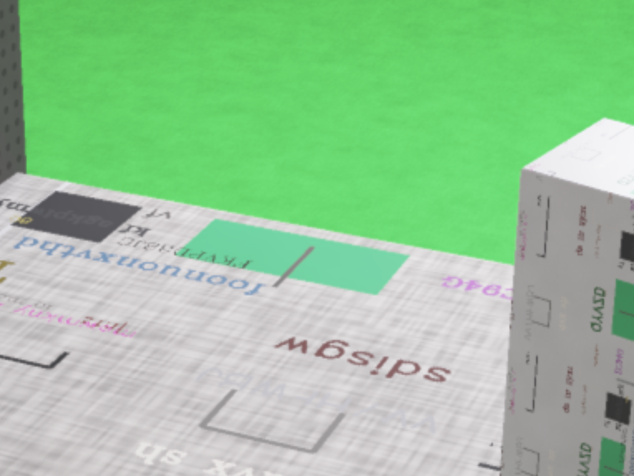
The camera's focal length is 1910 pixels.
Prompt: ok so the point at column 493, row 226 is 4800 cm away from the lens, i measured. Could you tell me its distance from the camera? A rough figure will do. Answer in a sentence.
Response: 4800 cm can't be right. It looks like about 291 cm.

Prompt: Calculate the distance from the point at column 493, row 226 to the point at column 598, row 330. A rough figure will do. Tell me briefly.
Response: Looks like 215 cm.

